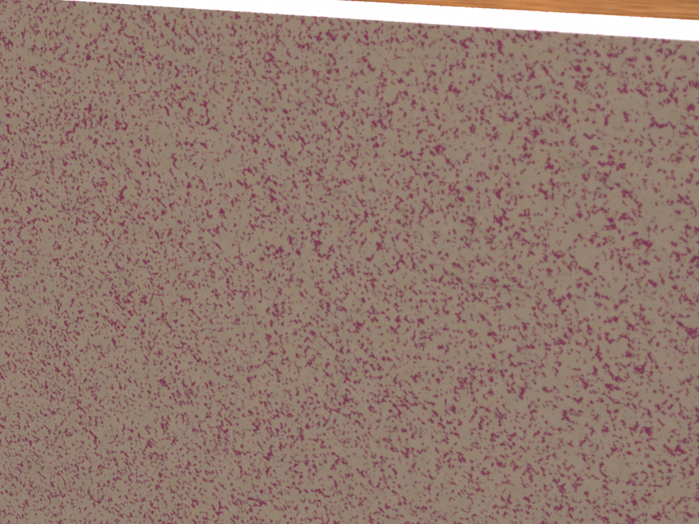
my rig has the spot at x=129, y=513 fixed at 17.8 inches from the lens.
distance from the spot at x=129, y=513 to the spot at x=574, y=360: 6.9 inches
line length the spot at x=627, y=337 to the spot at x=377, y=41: 3.6 inches
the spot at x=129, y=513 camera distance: 17.8 inches
